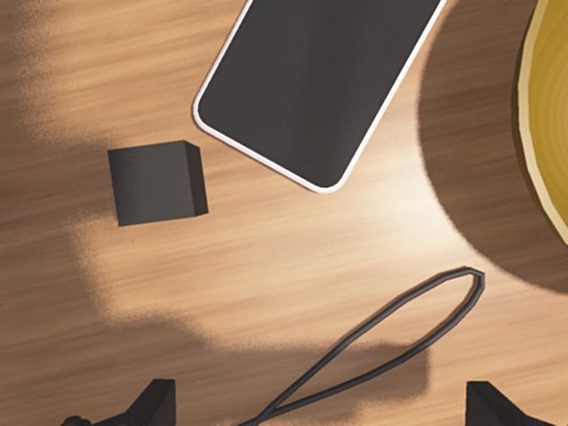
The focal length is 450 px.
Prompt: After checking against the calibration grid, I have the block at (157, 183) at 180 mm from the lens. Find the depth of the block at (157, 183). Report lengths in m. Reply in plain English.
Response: Along the camera's viewing axis, the block at (157, 183) is 0.18 m out.

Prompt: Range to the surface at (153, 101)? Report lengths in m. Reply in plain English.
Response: Along the camera's viewing axis, the surface at (153, 101) is 0.209 m out.

